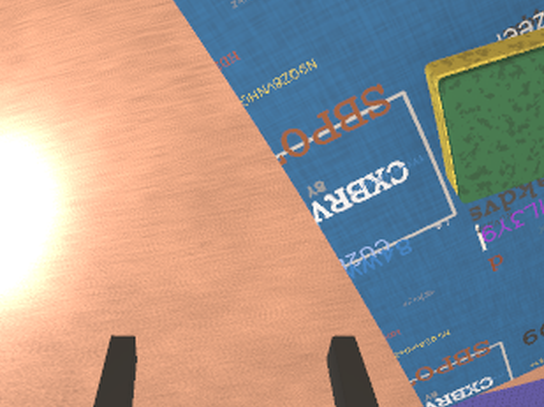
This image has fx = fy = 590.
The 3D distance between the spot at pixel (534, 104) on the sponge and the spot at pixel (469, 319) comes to 163 millimeters.
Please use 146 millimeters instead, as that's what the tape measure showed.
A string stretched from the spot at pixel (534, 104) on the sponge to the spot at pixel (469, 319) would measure 146 millimeters.
